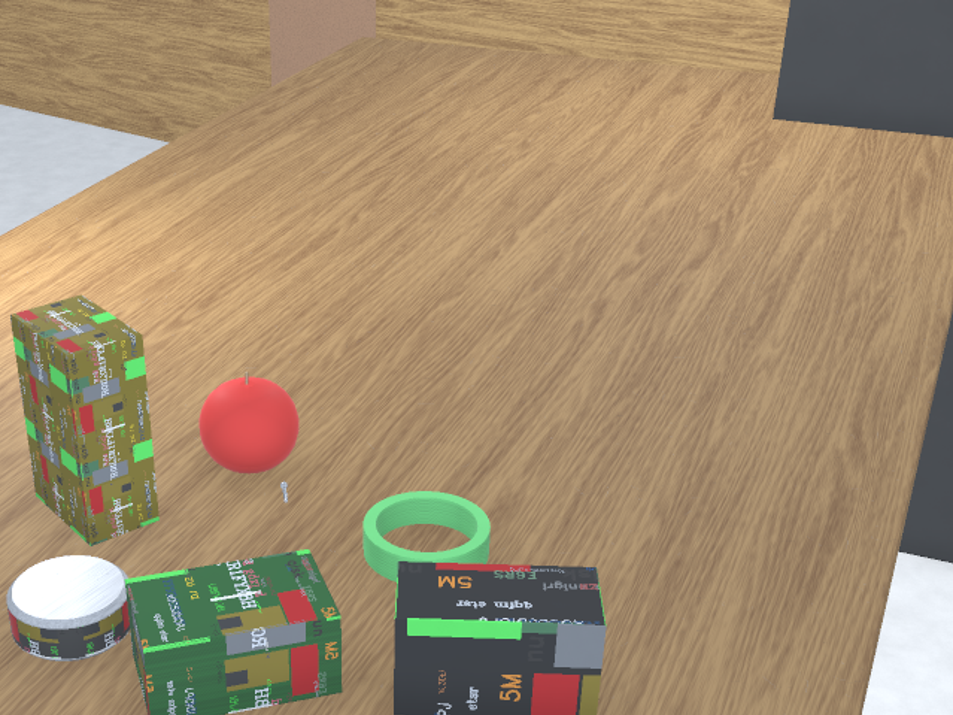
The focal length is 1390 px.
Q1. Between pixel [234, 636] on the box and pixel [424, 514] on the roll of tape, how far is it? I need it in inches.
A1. Roughly 10.4 inches.

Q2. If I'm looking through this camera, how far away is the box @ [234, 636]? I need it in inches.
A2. Roughly 34 inches.

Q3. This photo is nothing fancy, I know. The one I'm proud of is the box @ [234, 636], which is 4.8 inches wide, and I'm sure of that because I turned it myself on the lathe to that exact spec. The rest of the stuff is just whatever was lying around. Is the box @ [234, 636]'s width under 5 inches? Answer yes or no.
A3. Yes.

